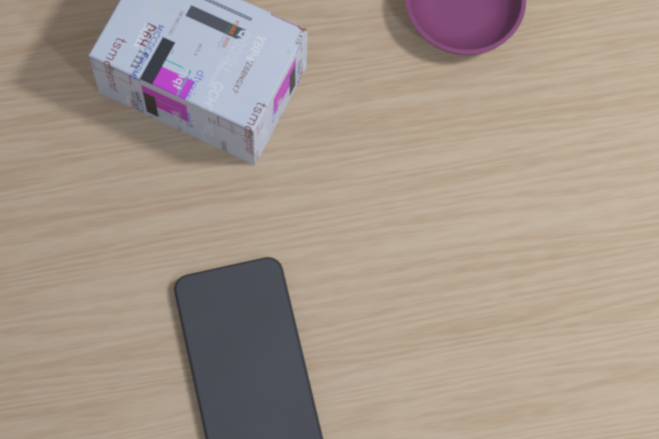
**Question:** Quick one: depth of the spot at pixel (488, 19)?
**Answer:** 45.2 in.

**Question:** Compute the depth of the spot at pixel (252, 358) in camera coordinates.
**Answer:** I'd say 42.1 in.

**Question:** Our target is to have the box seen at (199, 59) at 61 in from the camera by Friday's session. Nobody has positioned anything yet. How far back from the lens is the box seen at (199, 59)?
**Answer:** I'd say 42 in.

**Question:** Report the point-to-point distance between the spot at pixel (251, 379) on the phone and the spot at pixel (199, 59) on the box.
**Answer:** The distance is about 8.1 in.

